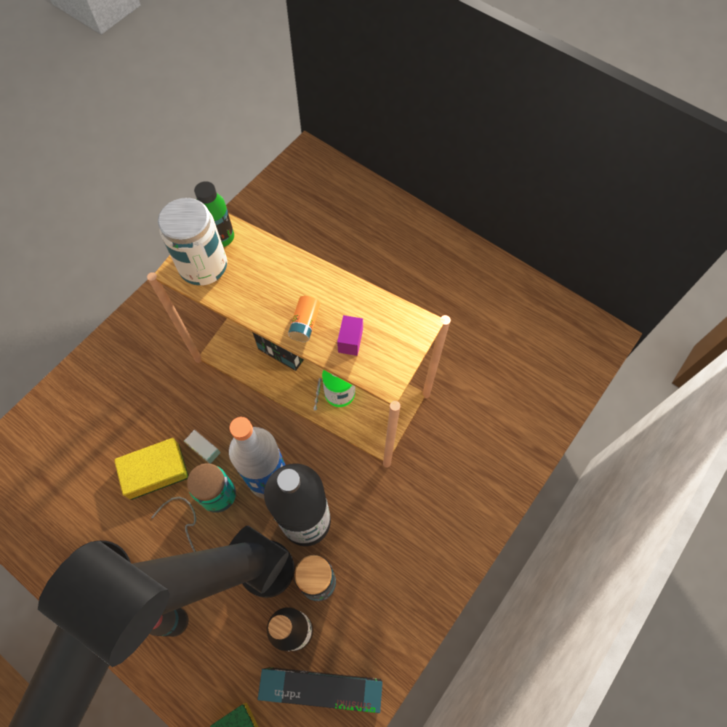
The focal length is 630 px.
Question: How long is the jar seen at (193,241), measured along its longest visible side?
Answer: 13 centimeters

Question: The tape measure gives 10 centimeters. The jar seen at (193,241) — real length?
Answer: 10 centimeters

